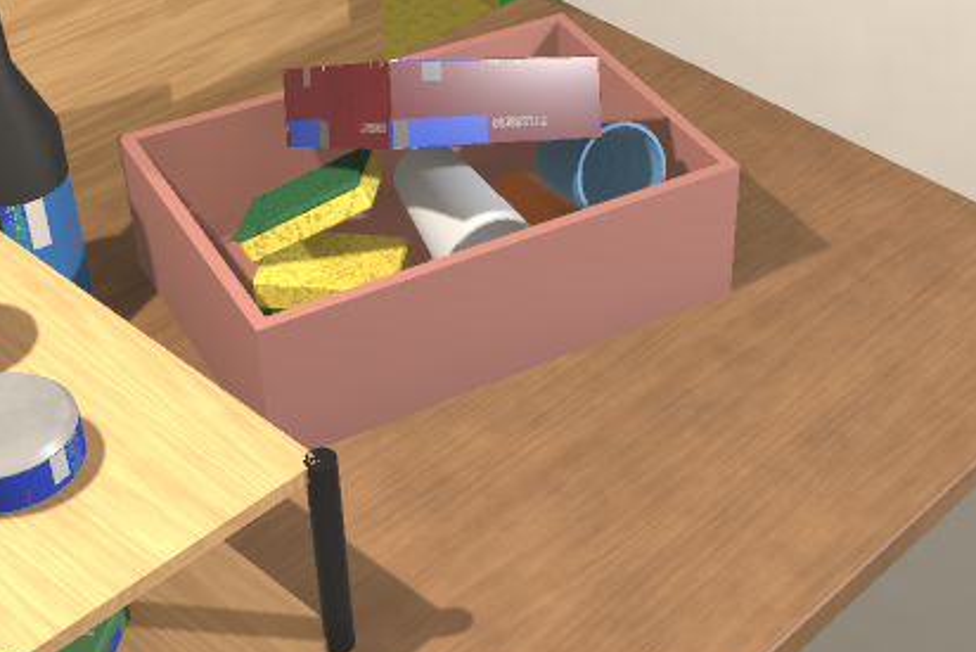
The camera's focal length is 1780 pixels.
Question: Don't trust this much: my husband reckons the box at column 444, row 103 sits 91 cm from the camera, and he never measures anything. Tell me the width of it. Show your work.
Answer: Distance ≈ 120.9 cm
Edges: (440, 59), (444, 146)
Apparent size = √((444 − 440)² + (146 − 59)²) = 87 px
Real size = distance × apparent size / focal length = 120.9 × 87 / 1780 = 5.9 cm
